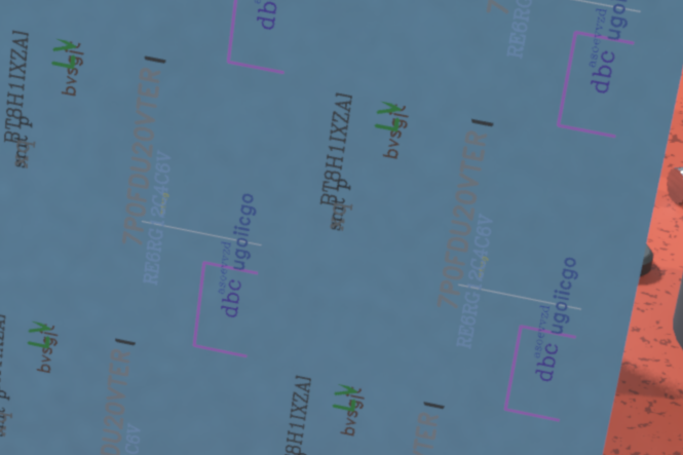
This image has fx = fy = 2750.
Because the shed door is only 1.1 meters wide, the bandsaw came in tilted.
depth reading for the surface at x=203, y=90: 0.62 meters.
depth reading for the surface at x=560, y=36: 0.6 meters.
